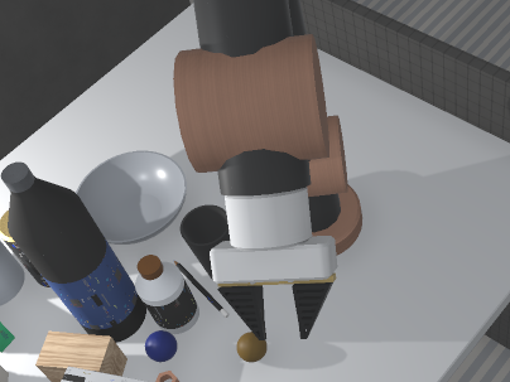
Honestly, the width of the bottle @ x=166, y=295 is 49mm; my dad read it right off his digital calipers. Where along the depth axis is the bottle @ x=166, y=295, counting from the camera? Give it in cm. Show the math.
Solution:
Actual span = 4.9 cm, as given
Edges: (145, 305), (185, 281)
Span in pixels = sqrt((185 - 145)**2 + (305 - 281)**2) = 47 px
Focal length ~ 830 px
Distance from the camera = focal length * actual span / span in pixels = 830 * 4.9 / 47 = 86.5 cm
